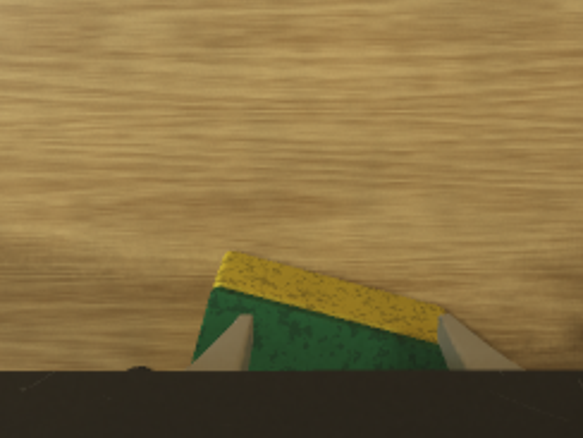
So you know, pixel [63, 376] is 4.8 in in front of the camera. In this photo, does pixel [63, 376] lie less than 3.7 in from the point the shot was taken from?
no
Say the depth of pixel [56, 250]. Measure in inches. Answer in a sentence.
In camera coordinates, pixel [56, 250] has a depth of 13.1 in.
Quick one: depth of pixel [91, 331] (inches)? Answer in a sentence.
The distance between the lens and pixel [91, 331] is 13.7 in.
